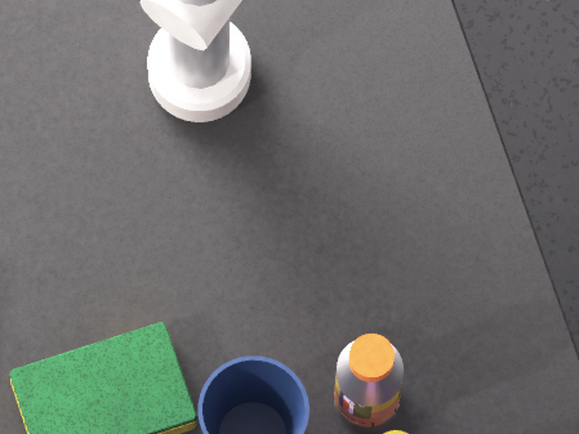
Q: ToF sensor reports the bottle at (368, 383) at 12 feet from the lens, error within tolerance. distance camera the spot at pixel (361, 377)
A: 12 feet
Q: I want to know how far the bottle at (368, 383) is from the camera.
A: 12 feet
